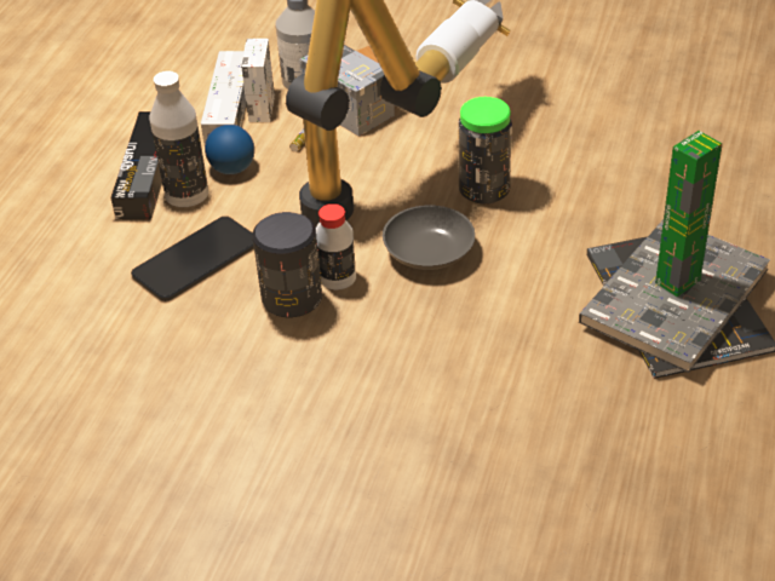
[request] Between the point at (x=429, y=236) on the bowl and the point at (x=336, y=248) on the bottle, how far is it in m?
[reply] approx. 0.16 meters
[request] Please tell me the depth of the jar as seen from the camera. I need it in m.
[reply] approx. 1.7 meters
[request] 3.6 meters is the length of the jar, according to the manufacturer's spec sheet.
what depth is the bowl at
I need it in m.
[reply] approx. 1.72 meters
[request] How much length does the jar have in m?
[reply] About 0.14 meters, going by the photo. Is 3.6 meters a typo?
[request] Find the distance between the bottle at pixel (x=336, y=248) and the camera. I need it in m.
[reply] approx. 1.61 meters
